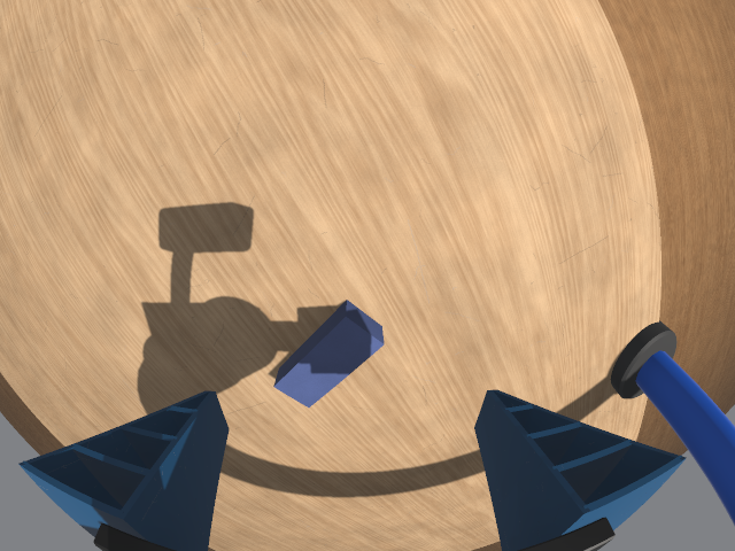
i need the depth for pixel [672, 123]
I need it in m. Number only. 0.736
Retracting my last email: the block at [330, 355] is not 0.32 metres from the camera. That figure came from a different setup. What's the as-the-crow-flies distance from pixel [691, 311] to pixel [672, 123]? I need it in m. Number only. 1.105
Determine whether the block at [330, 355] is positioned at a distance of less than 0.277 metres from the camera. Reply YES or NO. YES
